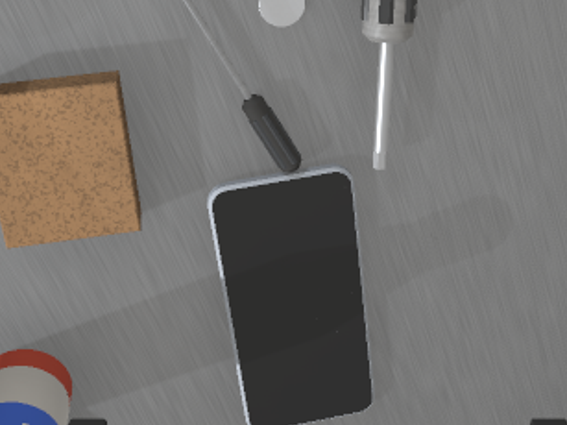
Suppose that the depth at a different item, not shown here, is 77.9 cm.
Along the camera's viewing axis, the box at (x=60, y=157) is 36.3 cm out.
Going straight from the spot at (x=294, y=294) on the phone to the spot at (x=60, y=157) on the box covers 14.7 cm.
